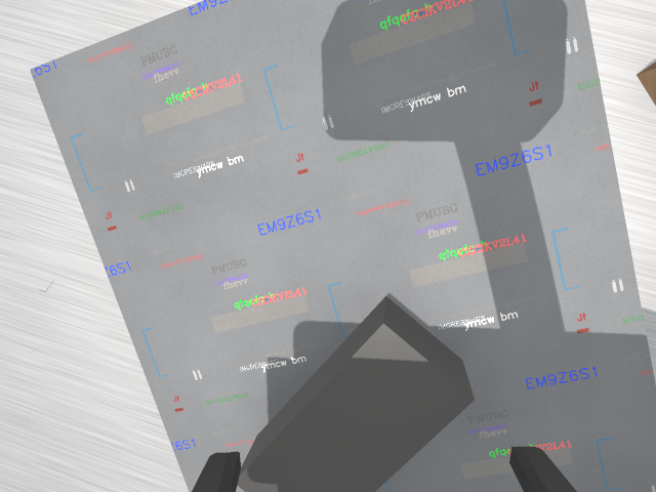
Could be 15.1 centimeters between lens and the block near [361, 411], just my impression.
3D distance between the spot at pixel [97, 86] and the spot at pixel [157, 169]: 3.3 centimeters.
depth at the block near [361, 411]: 13.2 centimeters.
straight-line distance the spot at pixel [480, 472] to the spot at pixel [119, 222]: 15.2 centimeters.
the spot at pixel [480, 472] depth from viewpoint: 15.6 centimeters.
